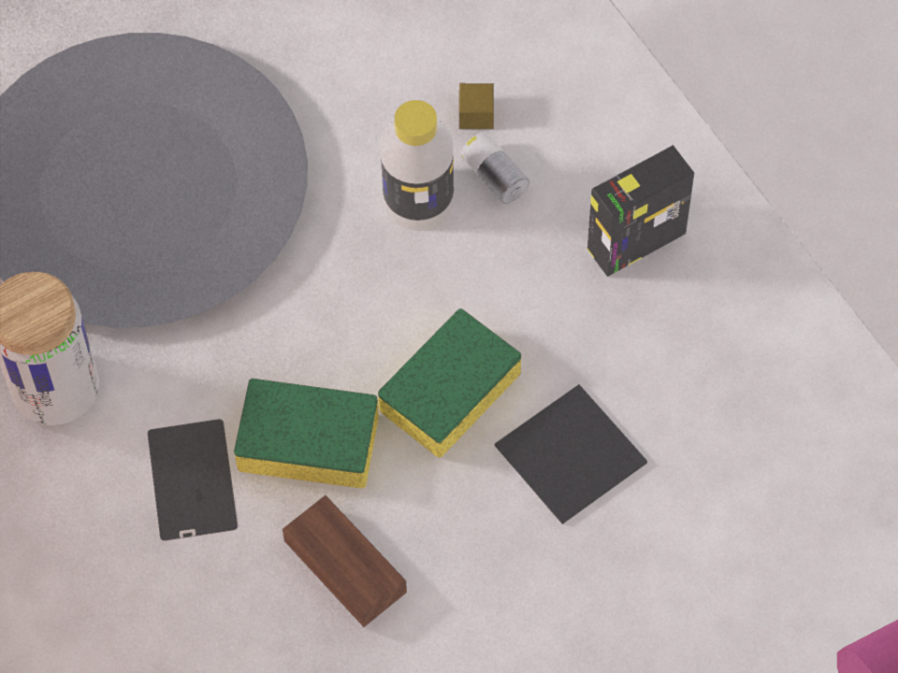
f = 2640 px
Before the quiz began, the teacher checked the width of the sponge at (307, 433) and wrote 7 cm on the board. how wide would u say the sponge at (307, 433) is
7 cm

